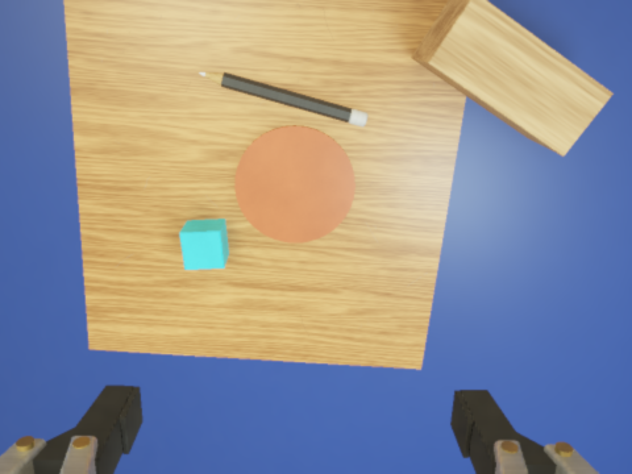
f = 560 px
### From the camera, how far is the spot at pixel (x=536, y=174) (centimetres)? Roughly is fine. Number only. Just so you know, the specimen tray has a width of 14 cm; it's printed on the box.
44

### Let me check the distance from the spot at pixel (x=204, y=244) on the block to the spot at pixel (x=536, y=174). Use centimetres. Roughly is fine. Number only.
26

